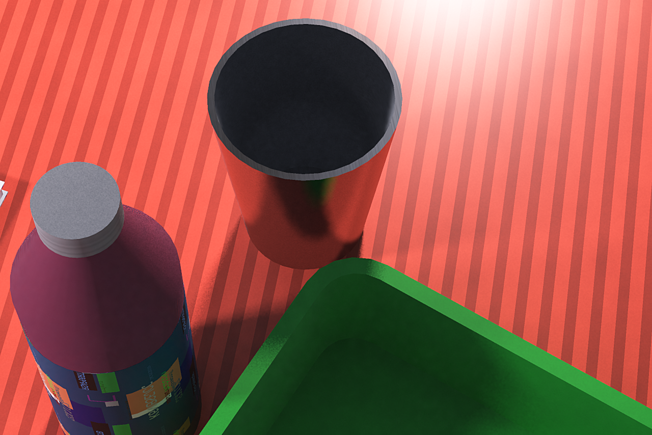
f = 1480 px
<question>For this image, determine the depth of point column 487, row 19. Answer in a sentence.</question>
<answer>Seen from the camera, point column 487, row 19 lies at a depth of 759 millimetres.</answer>
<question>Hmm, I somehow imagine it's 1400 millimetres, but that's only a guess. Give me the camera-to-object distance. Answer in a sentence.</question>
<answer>The depth of point column 487, row 19 is 759 millimetres.</answer>
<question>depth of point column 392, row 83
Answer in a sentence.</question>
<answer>The camera sees point column 392, row 83 at a depth of 617 millimetres.</answer>
